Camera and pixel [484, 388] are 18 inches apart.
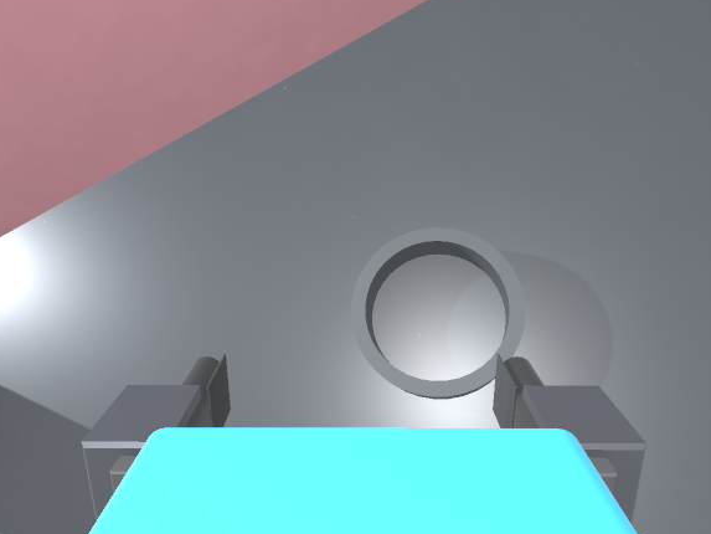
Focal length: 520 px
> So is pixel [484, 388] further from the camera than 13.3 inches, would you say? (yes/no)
Yes.
